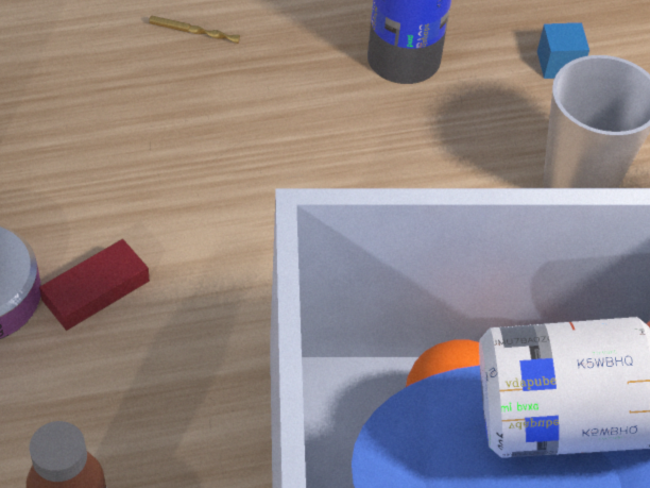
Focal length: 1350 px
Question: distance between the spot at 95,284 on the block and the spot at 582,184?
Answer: About 35.6 centimeters

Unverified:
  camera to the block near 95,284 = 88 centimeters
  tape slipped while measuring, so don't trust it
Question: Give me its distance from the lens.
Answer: About 93 centimeters

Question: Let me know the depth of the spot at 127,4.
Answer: About 112.4 centimeters

